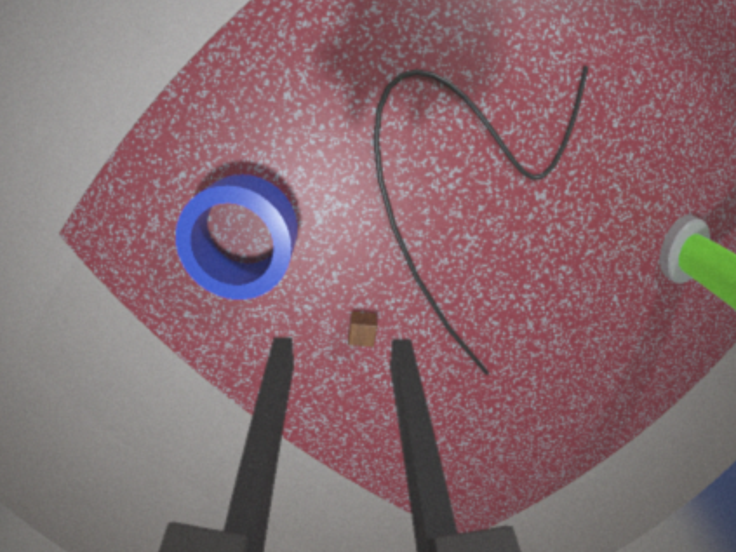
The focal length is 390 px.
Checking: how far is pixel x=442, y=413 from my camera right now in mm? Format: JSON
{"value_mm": 481}

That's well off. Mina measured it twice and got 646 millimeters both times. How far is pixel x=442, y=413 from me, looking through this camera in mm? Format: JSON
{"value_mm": 646}

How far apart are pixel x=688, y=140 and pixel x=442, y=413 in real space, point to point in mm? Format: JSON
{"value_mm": 627}

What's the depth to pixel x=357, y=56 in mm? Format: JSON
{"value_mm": 397}

